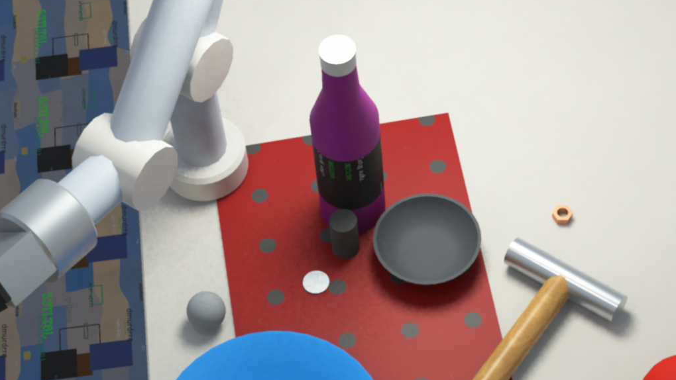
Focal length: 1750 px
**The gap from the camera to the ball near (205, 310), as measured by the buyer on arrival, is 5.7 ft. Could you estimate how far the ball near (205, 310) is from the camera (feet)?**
It's 5.7 ft, as stated.

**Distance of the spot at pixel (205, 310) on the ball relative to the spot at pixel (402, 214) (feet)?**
It comes to 0.8 ft.

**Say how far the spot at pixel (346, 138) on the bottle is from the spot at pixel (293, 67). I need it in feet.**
I get 0.9 ft.

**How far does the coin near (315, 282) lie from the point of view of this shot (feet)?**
It's 5.9 ft away.

